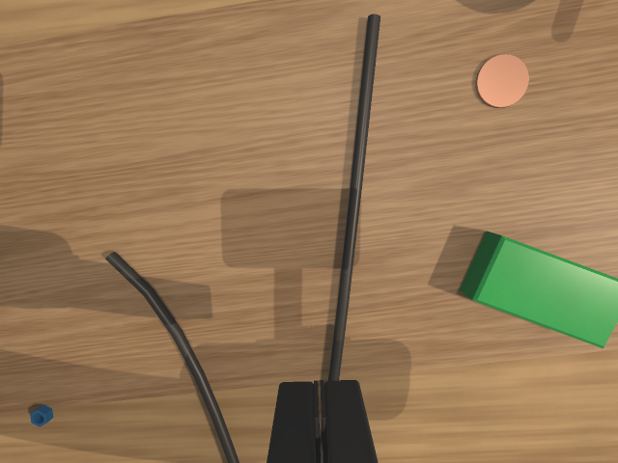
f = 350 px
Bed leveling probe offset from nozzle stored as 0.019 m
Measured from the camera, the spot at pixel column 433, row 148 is 0.175 m away.
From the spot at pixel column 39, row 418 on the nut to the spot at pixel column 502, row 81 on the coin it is 0.315 m.
